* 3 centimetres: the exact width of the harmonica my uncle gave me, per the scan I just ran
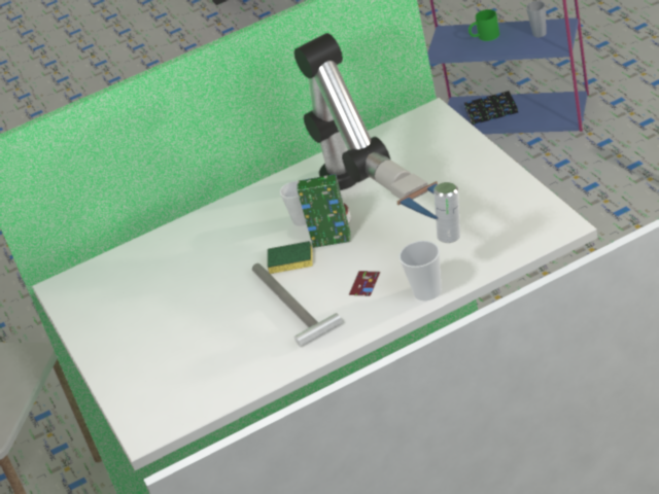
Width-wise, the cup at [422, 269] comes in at 8 centimetres.
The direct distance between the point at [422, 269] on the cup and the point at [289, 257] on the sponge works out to 39 centimetres.
